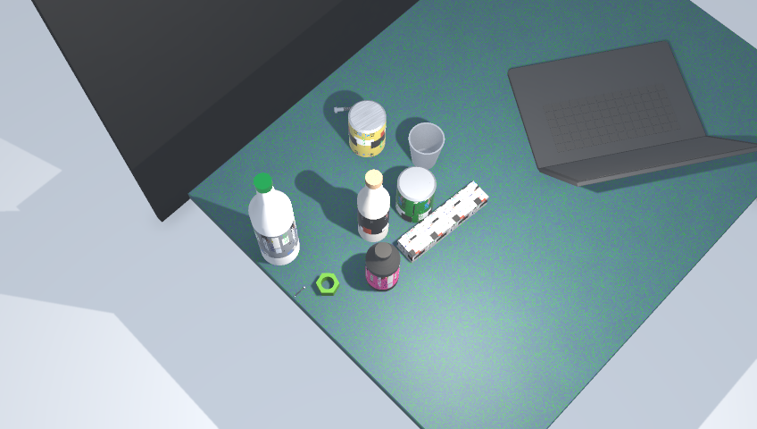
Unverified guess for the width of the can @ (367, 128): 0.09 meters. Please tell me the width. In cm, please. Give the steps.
Depth: about 166.0 cm
Endpoints: (348, 128), (385, 128)
Size in pixels = 385 - 348 = 37 px
Focal length: about 860 px
Physical size = depth * size in pixels / focal length = 166.0 * 37 / 860 = 7.1 cm
